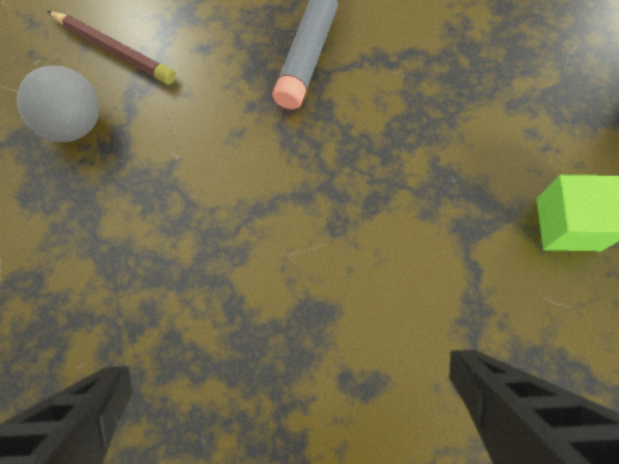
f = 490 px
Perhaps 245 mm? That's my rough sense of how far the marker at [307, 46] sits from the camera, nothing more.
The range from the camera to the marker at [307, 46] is 272 mm.
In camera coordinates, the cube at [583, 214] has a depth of 220 mm.
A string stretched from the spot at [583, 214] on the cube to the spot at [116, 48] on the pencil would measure 266 mm.
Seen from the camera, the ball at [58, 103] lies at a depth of 244 mm.
